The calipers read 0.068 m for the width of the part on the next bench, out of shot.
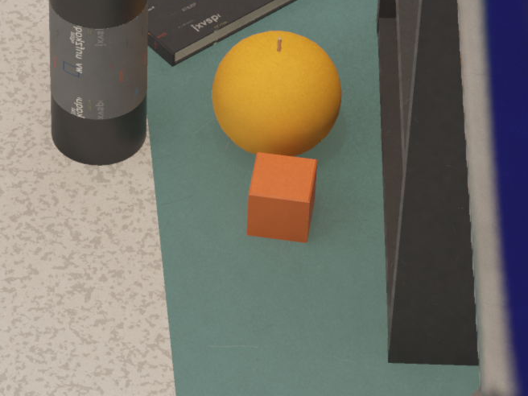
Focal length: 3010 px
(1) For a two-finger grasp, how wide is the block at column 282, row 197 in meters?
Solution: 0.04 m
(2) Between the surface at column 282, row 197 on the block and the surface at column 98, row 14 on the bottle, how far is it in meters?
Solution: 0.16 m
